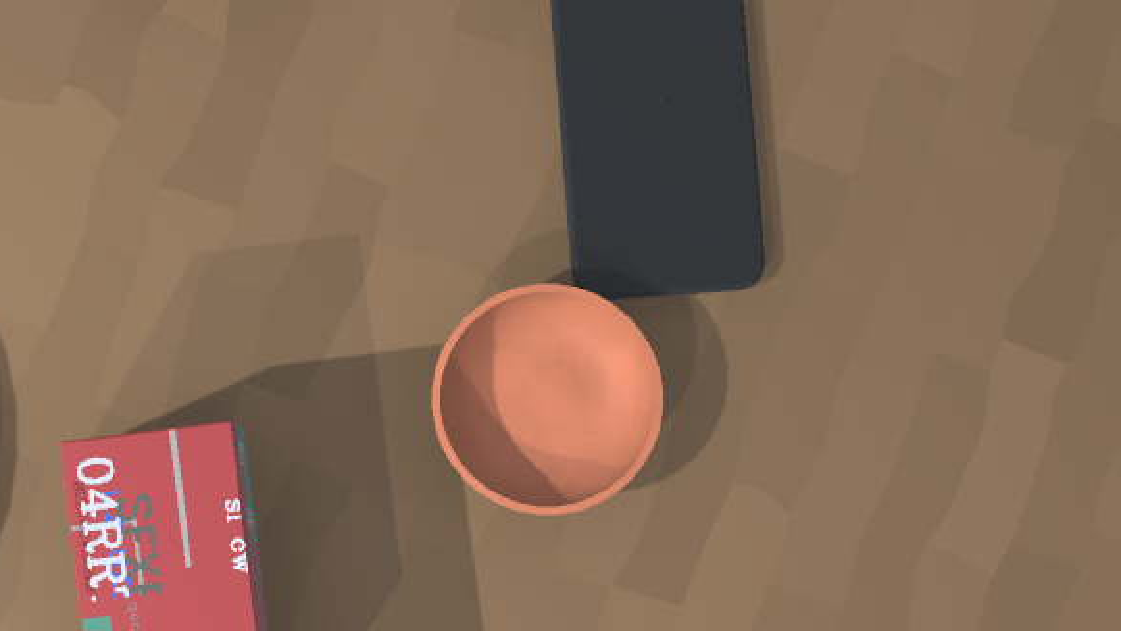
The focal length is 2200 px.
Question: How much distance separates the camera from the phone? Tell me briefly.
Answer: It's about 83 cm away.

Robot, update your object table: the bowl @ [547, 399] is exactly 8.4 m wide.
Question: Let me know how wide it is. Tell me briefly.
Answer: 8.4 m can't be right. It looks like about 8.4 cm.

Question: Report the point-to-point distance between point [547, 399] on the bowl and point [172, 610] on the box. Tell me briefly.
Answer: Close to 16.9 cm.

